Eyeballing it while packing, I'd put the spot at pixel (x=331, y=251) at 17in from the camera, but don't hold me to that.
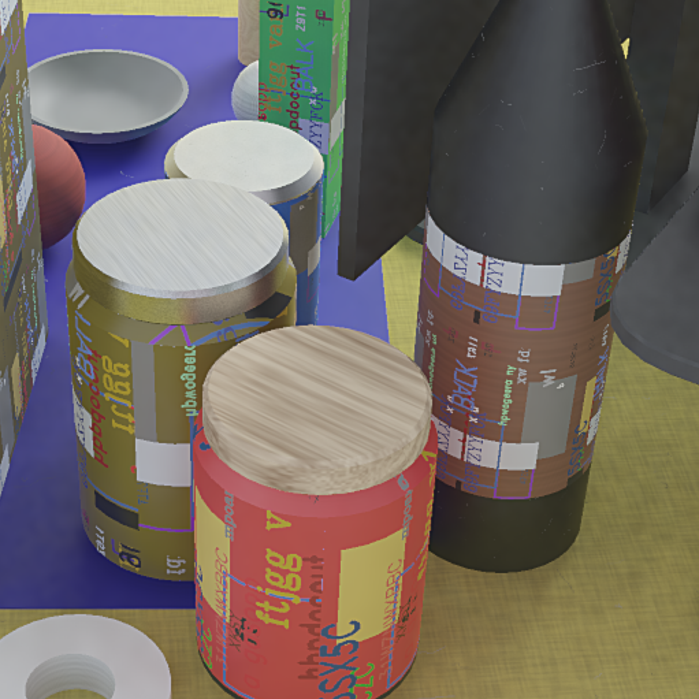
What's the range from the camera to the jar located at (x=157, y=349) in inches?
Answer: About 24in
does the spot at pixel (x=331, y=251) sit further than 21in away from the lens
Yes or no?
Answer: Yes
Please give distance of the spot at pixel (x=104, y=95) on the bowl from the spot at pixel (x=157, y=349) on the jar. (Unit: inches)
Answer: About 16in
